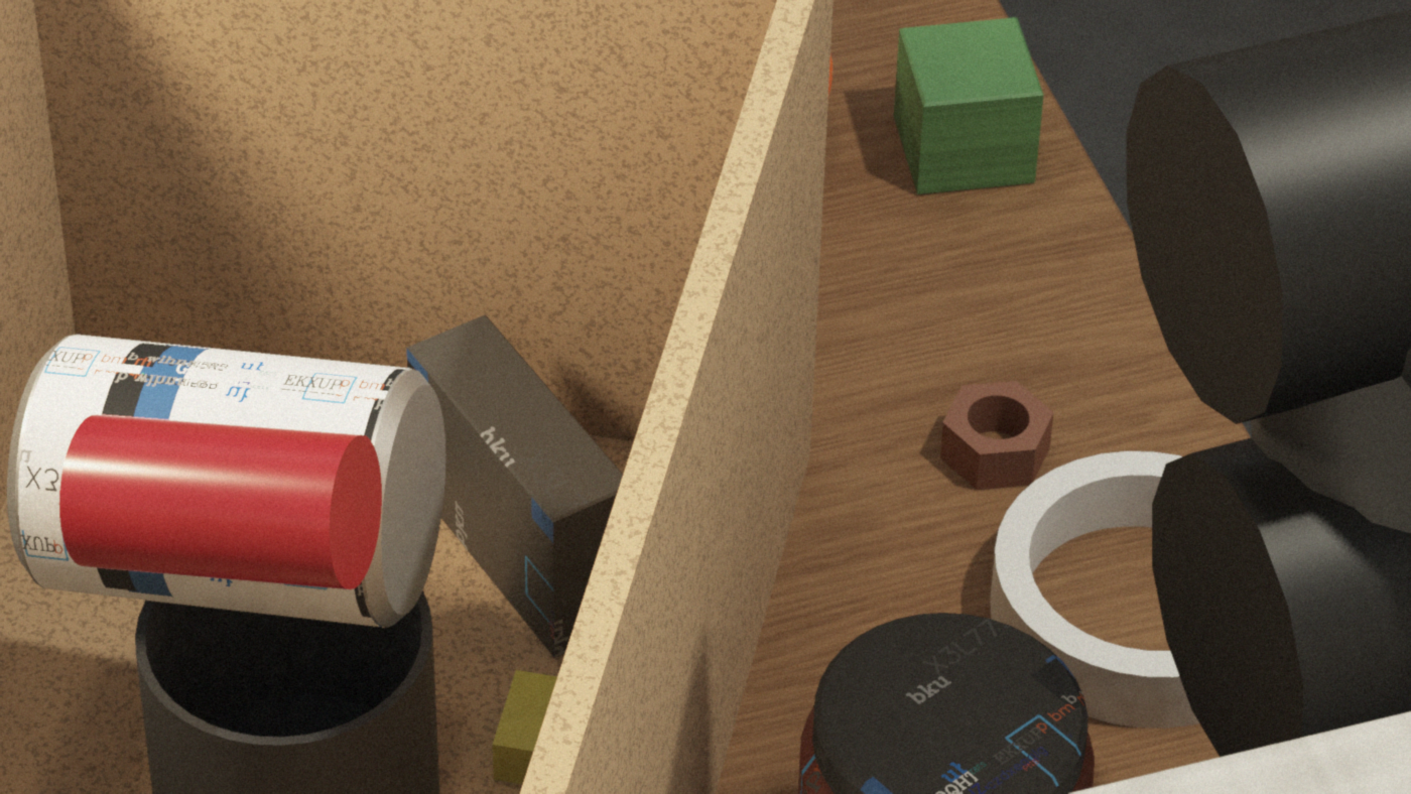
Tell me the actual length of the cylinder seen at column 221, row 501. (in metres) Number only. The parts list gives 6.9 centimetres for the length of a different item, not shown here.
0.086
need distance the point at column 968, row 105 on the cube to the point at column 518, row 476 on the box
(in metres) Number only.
0.256
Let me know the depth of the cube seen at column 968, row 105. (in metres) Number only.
1.431
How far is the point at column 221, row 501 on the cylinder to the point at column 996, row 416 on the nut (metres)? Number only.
0.35
